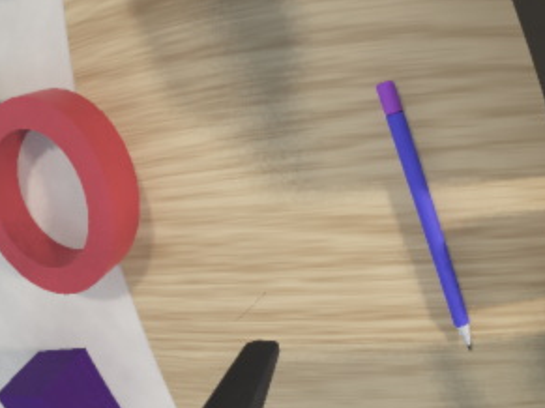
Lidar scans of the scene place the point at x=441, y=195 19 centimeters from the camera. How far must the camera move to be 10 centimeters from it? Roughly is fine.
It works out to 9 centimeters.
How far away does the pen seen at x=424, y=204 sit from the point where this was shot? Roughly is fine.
The distance between the lens and the pen seen at x=424, y=204 is 19 centimeters.
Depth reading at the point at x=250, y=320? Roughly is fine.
The depth of the point at x=250, y=320 is 24 centimeters.
